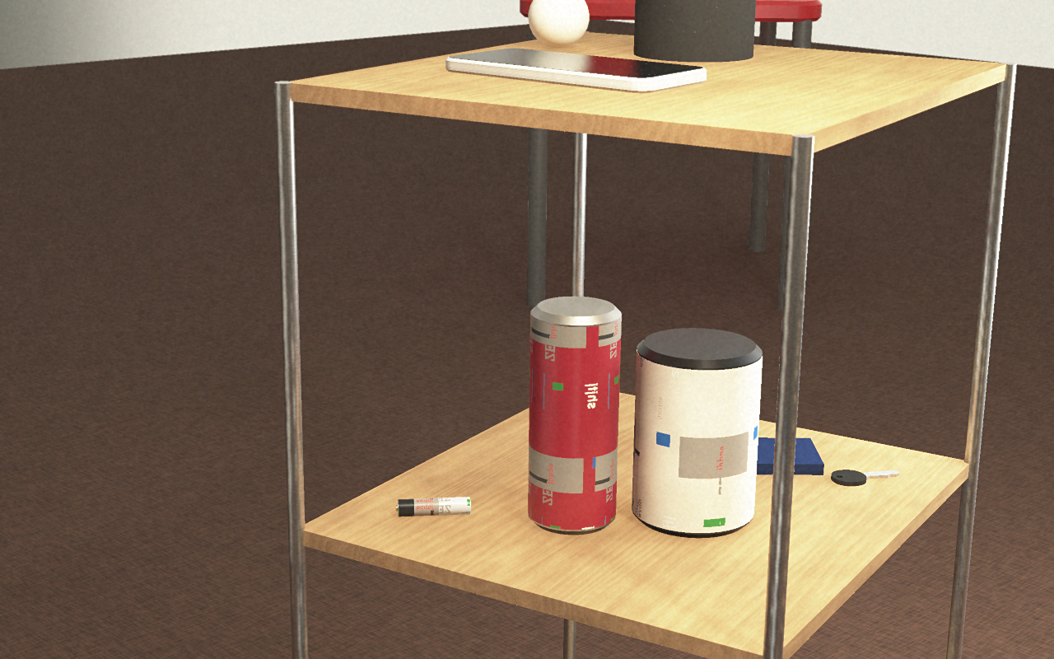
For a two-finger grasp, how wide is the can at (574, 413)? 52mm
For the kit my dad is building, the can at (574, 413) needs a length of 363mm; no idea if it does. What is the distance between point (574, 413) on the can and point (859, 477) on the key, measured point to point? 223mm
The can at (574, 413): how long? 139mm
